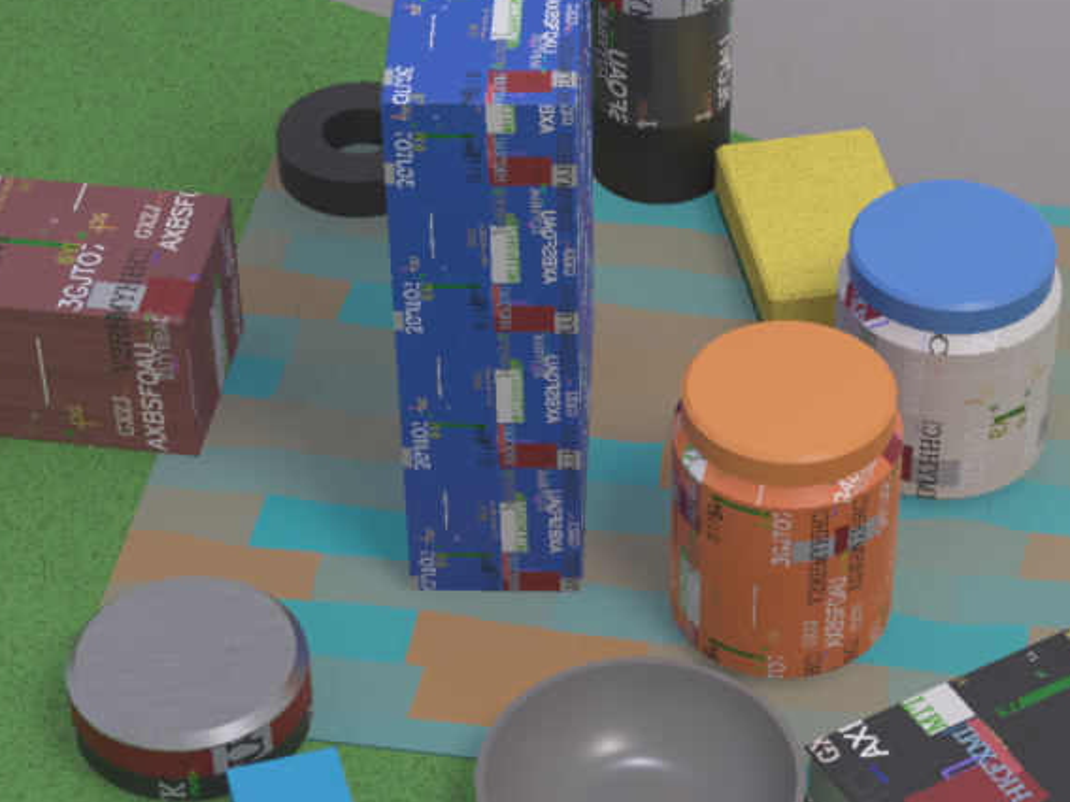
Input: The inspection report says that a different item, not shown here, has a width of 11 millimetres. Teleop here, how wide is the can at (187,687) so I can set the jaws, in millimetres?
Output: approximately 83 millimetres
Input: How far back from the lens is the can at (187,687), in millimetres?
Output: approximately 1168 millimetres
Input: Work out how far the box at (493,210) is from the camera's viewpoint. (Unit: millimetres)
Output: approximately 1131 millimetres
